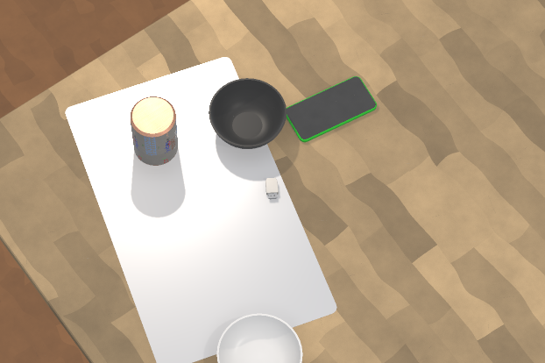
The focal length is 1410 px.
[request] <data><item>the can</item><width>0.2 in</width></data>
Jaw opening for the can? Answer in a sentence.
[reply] 0.2 in can't be right. It looks like about 0.2 feet.
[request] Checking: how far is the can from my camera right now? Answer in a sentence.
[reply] I'd say 7.4 feet.
